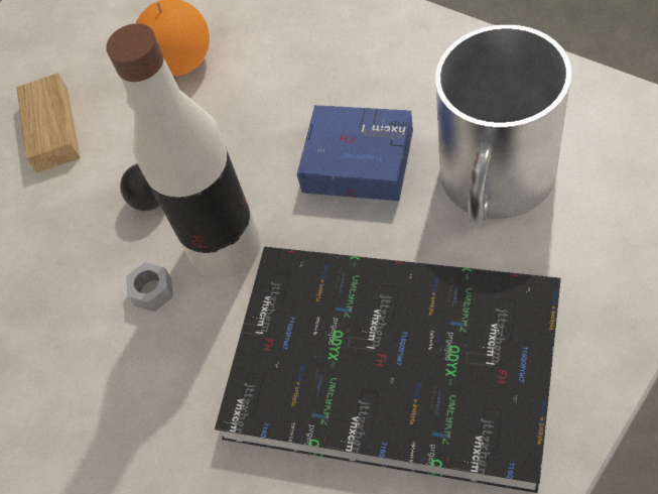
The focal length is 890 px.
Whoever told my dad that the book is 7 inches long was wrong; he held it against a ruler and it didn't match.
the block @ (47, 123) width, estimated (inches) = 1.8
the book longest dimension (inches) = 8.6
